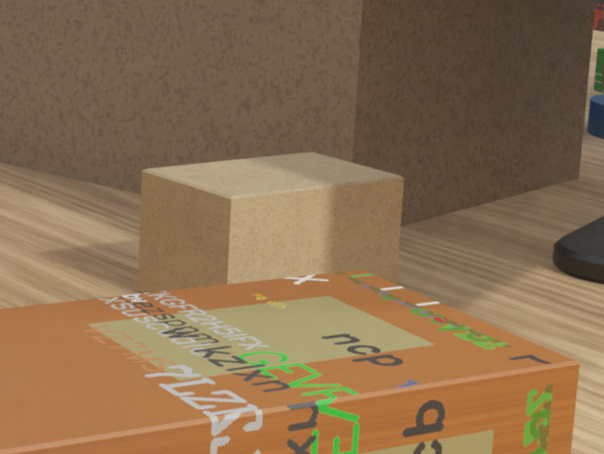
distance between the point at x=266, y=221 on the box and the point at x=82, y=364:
17.2 centimetres
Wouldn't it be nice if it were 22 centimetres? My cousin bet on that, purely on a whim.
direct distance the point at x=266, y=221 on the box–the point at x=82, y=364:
17.2 centimetres
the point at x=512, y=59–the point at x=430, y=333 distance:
35.4 centimetres
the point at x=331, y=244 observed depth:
58.4 centimetres
